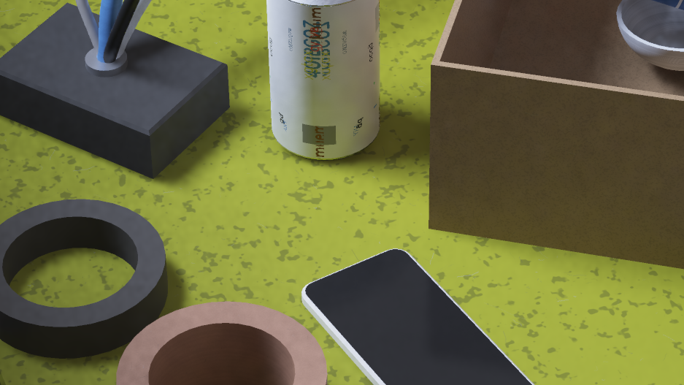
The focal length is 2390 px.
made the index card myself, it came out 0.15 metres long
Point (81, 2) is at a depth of 1.44 metres.
